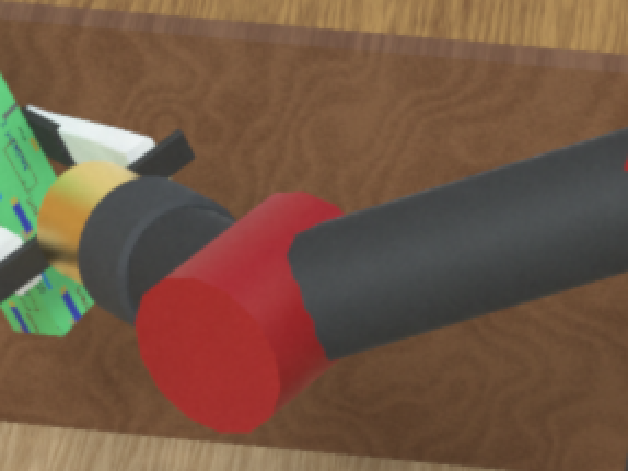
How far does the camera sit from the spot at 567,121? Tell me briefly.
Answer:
Relative to the camera, the spot at 567,121 sits at a depth of 2.32 m.
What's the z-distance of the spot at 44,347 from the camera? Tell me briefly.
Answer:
The distance from the camera to the spot at 44,347 is 2.45 m.
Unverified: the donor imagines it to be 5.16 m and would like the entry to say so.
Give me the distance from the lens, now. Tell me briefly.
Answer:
Along the camera's viewing axis, the spot at 44,347 is 2.45 m out.
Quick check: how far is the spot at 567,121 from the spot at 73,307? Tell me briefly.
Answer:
Straight-line distance, the spot at 567,121 to the spot at 73,307: 0.38 m.
